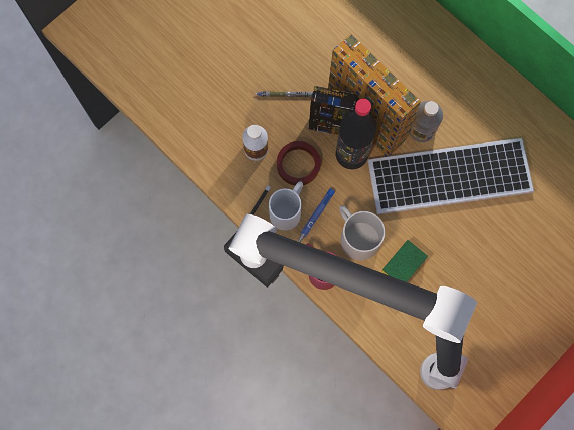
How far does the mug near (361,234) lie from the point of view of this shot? 1.92 m.
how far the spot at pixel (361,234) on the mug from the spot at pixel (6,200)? 1.27 m.
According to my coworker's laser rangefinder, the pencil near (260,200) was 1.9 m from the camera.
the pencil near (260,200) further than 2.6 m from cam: No.
